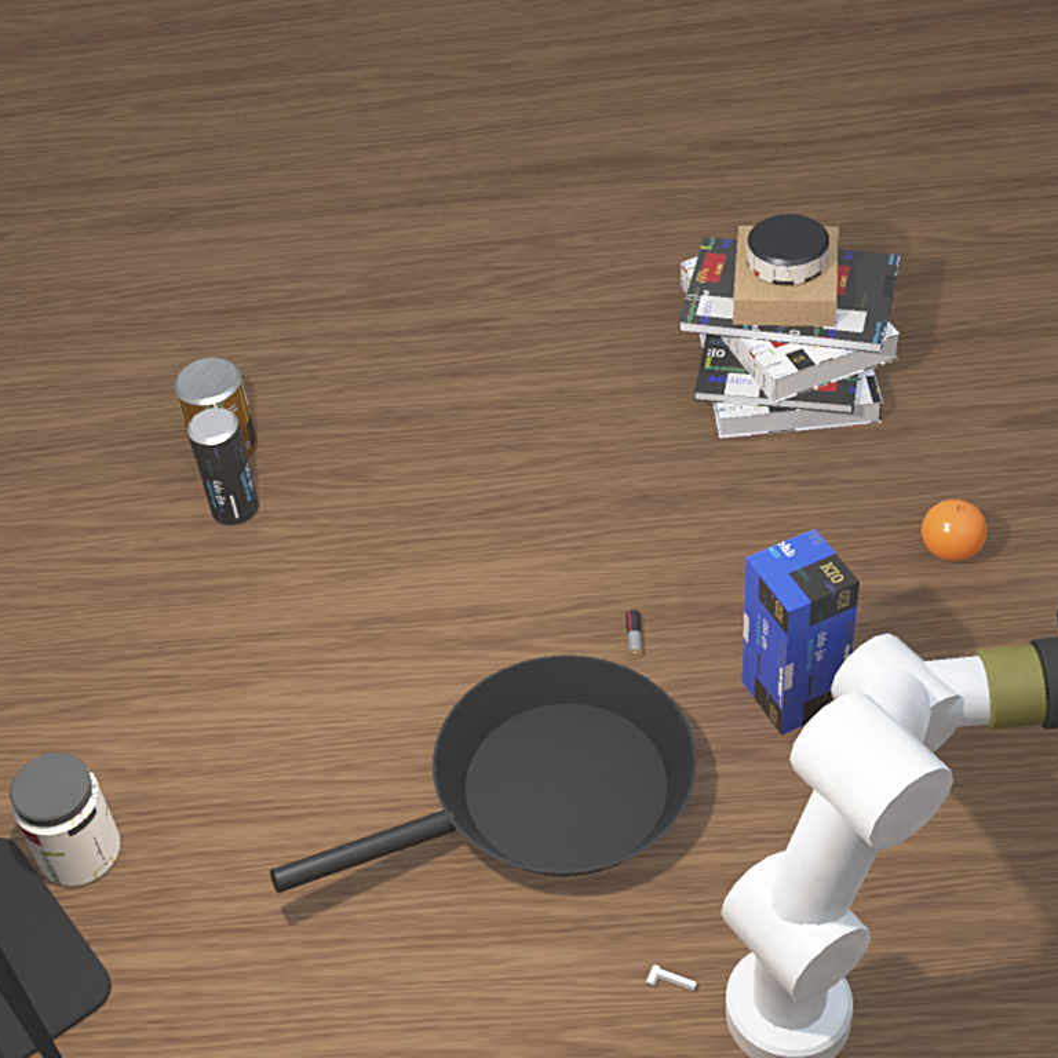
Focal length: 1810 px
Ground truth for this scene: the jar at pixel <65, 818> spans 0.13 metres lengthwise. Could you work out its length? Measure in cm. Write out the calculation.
True span ≈ 13.0 cm, as given
So the length is 13.0 cm.
